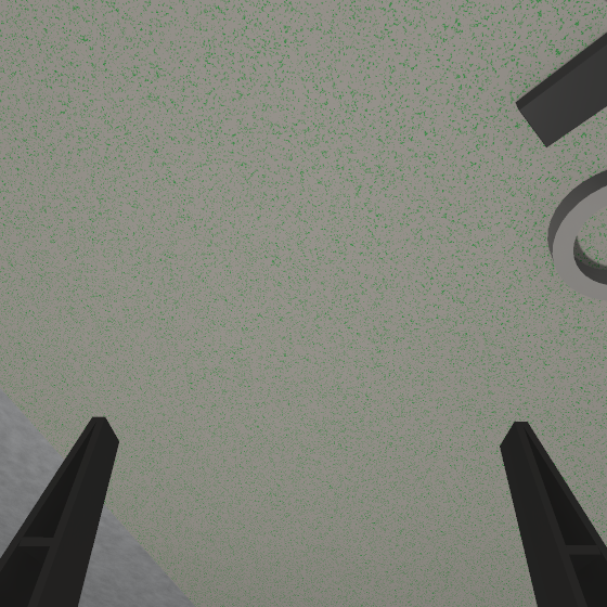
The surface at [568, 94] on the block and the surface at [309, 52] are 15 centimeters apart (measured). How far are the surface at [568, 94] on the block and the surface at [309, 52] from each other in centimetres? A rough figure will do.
15 centimeters
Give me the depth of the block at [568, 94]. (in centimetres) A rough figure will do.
28 centimeters
